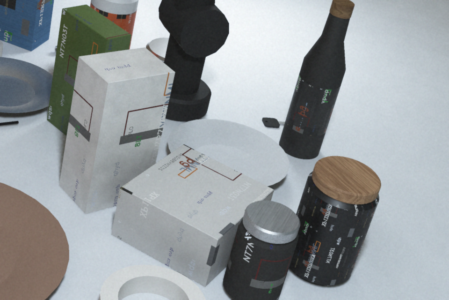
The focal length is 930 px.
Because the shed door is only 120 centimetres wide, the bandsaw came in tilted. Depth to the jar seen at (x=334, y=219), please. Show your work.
True size ~ 8.3 cm
Endpoints: (297, 209), (366, 232)
Apparent size = sqrt((366 - 297)**2 + (232 - 209)**2) = 73 px
Distance from the camera = focal length * true size / apparent size = 930 * 8.3 / 73 = 105.7 cm
